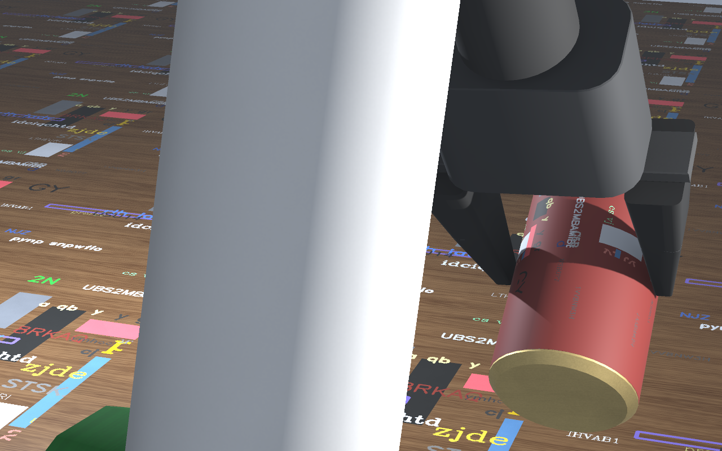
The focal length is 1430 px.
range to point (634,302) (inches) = 24.5
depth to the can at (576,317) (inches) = 24
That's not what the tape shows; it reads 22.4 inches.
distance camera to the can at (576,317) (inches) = 22.4
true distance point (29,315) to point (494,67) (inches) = 26.7
